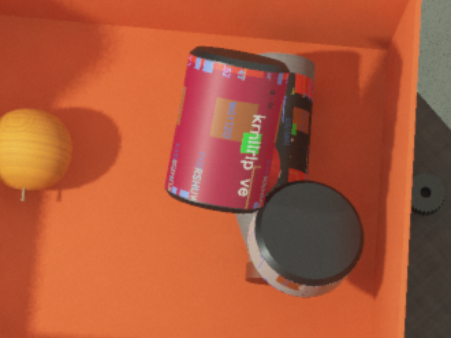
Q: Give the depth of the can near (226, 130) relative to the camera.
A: 1.29 m
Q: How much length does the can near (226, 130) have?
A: 0.12 m
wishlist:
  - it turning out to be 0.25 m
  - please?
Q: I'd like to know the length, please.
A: 0.12 m
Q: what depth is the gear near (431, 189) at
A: 1.47 m
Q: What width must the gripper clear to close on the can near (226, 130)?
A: 0.07 m
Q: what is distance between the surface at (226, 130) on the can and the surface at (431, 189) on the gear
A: 0.25 m
